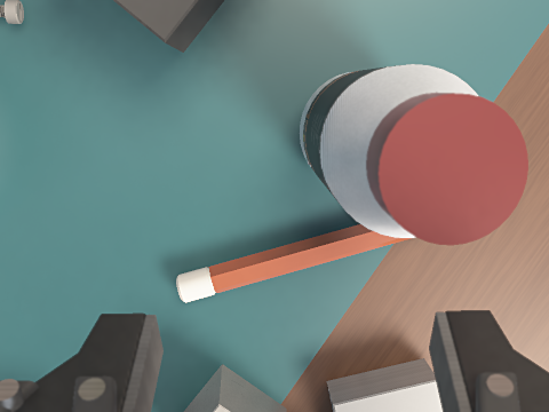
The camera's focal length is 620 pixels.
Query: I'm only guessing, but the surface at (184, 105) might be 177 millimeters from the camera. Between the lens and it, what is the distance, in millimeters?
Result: Maybe 218 millimeters.
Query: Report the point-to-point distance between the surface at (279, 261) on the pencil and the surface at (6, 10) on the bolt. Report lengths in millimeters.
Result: Somewhere around 121 millimeters.
